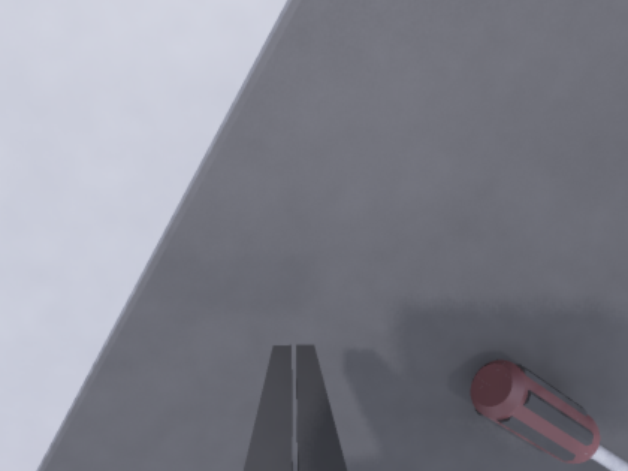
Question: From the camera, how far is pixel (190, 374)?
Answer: Estimated at 16.9 cm.

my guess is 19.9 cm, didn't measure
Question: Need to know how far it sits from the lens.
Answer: 16.9 cm.

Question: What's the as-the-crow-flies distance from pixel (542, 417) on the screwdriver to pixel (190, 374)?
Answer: Roughly 13.6 cm.

